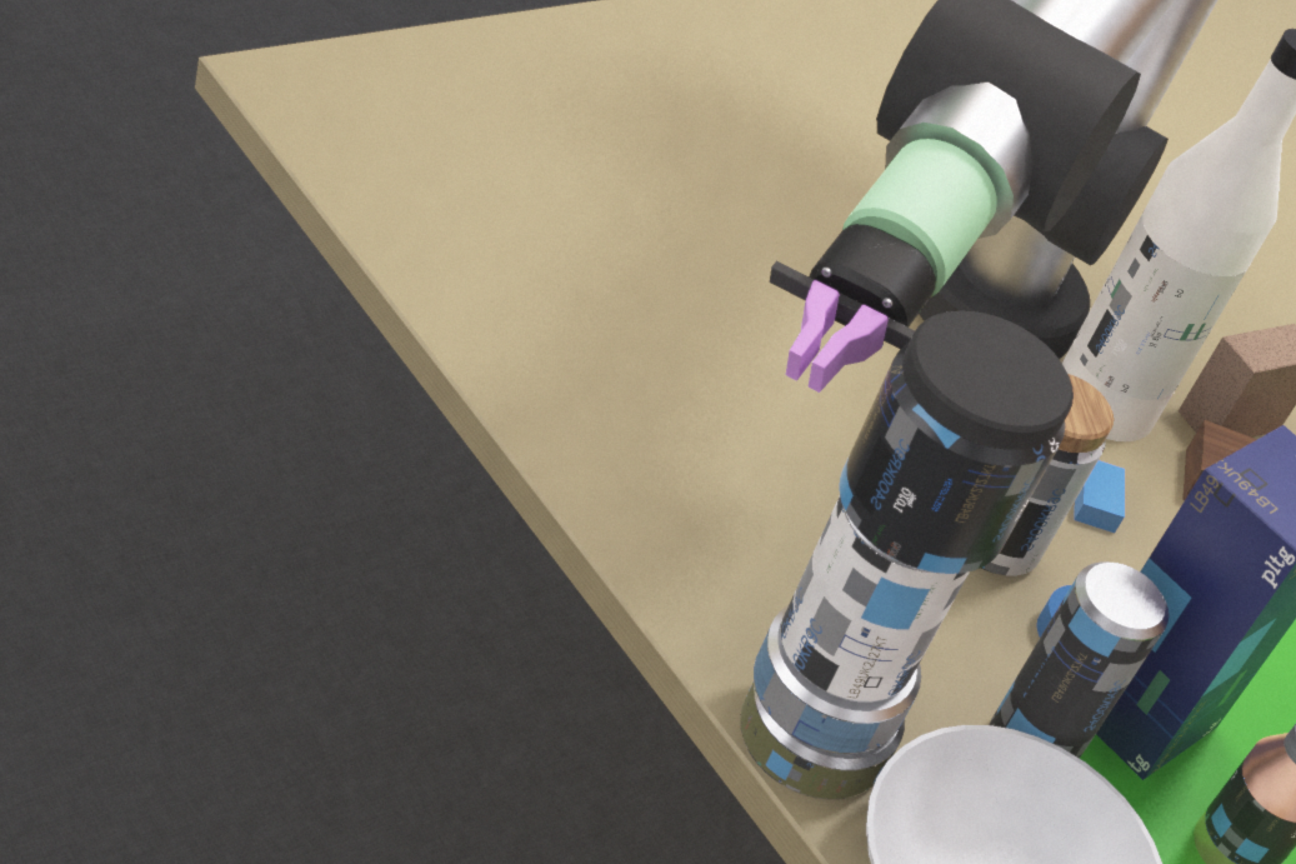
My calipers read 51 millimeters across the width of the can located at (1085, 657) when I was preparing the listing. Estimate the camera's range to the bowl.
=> 1091 millimeters
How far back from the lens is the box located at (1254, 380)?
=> 1365 millimeters
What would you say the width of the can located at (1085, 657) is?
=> 51 millimeters
